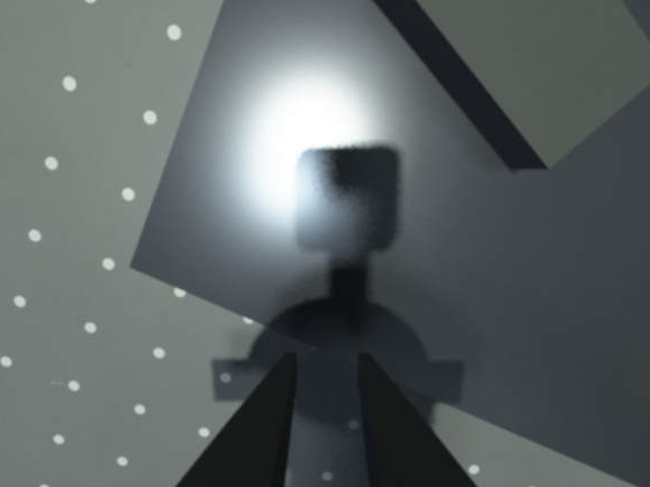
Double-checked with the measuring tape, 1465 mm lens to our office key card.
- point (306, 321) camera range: 124 mm
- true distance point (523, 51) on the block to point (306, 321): 105 mm
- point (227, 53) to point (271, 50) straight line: 14 mm
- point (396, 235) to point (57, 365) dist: 140 mm
